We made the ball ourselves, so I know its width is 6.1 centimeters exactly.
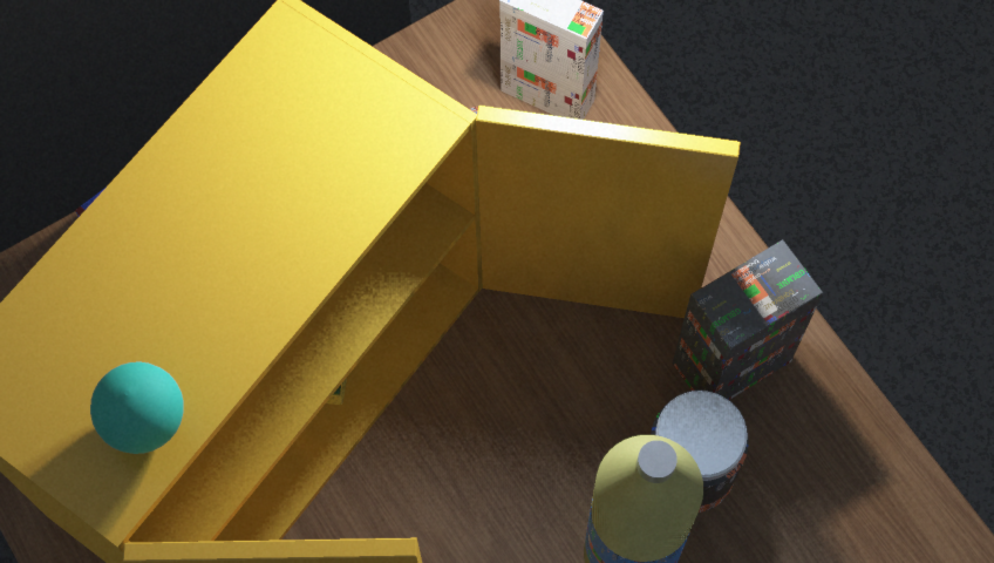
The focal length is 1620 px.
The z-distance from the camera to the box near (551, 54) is 150.6 centimeters.
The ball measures 6.1 centimeters across.
